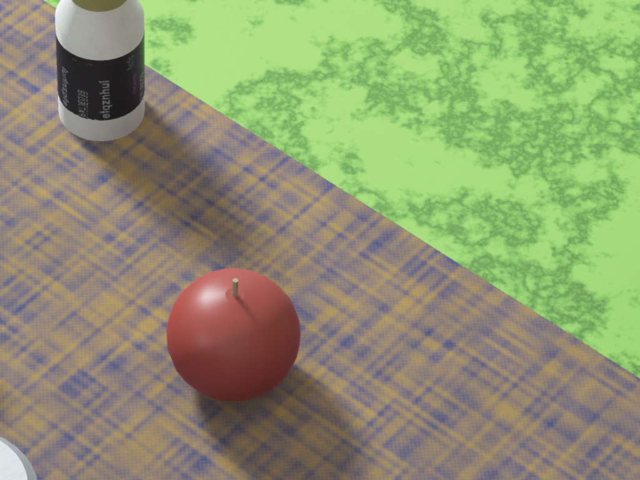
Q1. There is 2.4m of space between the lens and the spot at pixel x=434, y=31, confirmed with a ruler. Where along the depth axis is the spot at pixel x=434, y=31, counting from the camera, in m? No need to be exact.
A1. 2.4

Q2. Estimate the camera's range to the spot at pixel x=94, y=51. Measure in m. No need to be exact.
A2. 1.2

